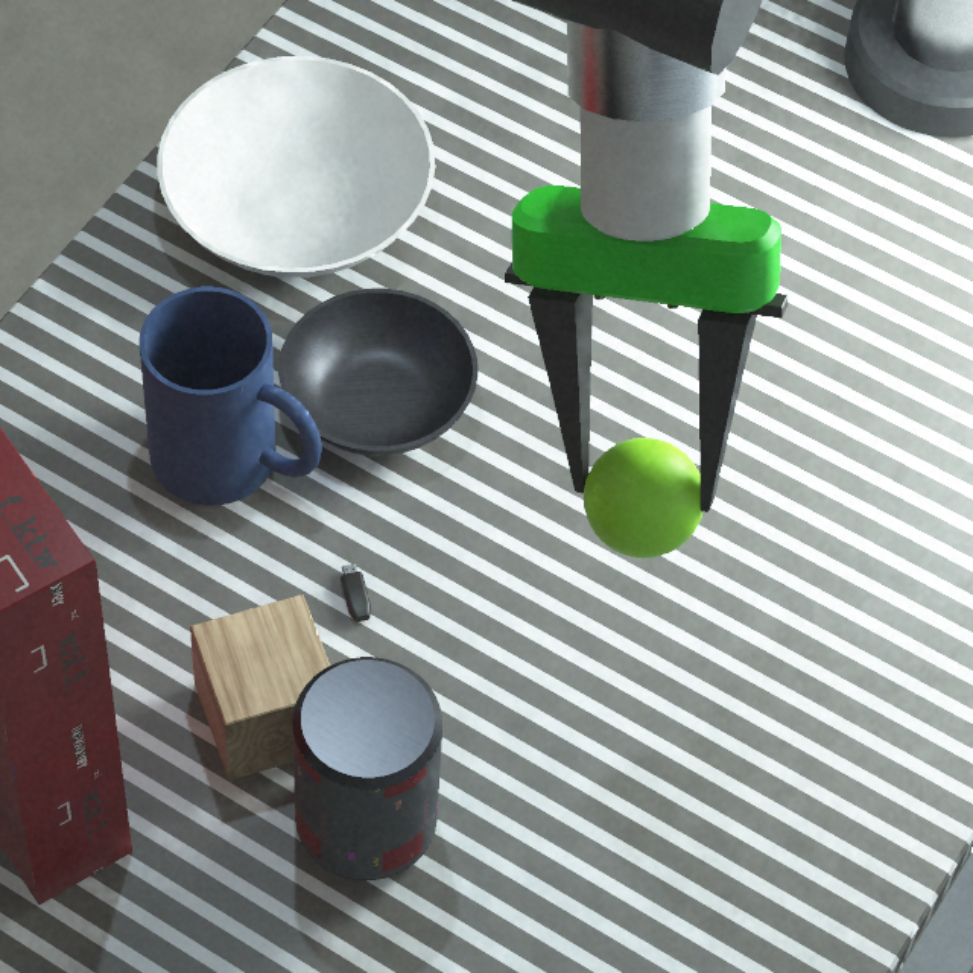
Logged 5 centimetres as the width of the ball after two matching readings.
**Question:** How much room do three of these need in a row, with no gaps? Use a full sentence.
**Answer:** That comes to 15 centimetres.

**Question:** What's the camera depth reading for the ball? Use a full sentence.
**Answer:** The distance from the camera to the ball is 131 centimetres.

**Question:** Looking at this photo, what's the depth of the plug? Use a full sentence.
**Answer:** The depth of the plug is 152 centimetres.

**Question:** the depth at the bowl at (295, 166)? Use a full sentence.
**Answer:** Along the camera's viewing axis, the bowl at (295, 166) is 168 centimetres out.

